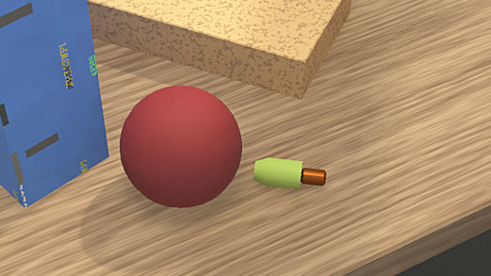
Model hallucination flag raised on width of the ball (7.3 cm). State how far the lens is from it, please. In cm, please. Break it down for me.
Real size ~ 6.3 cm
Opposite edges: (120, 146), (241, 146)
Size in pixels = 241 - 120 = 121 px
Focal length ~ 850 px
Depth = focal length * real size / size in pixels = 850 * 6.3 / 121 = 44.3 cm
